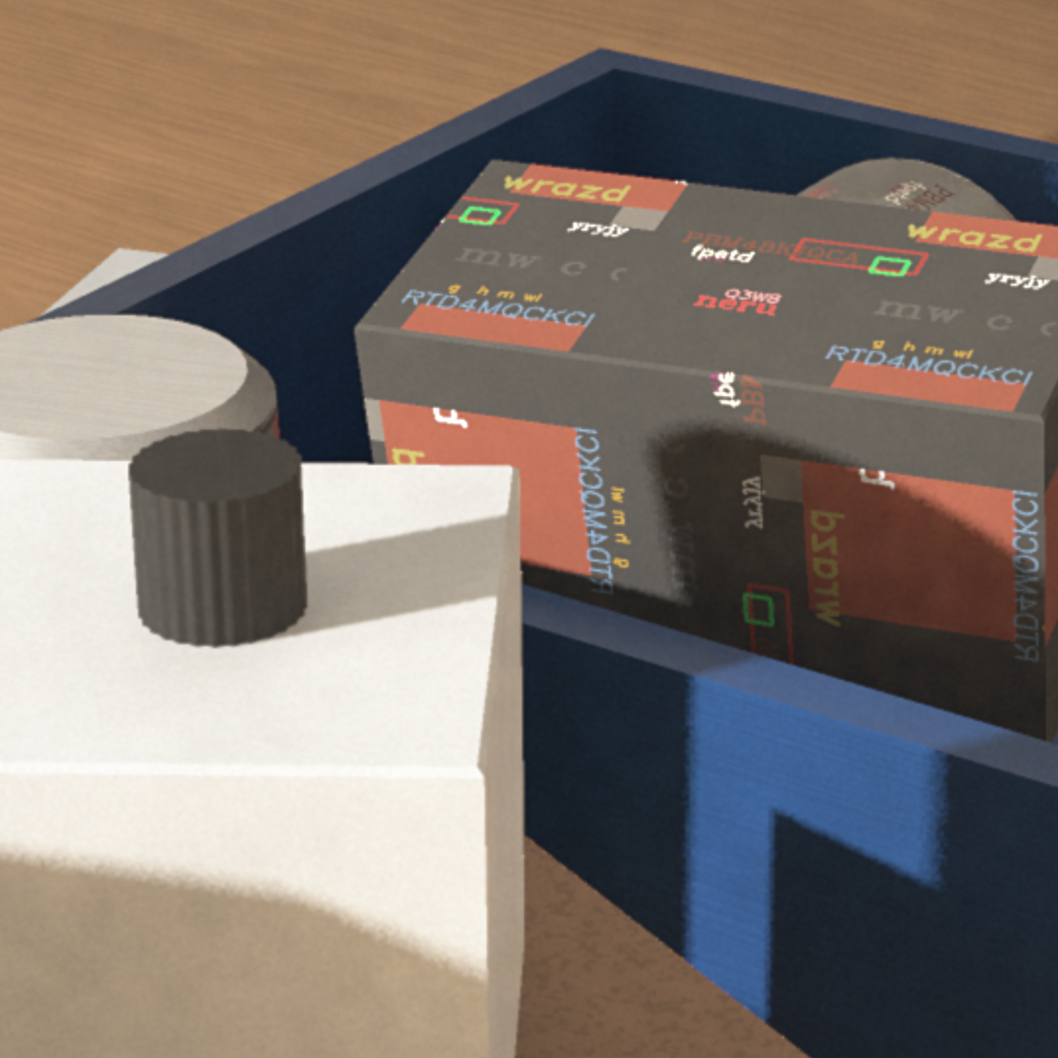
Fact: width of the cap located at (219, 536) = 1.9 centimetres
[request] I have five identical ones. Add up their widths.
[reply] That would be 9.5 centimetres.
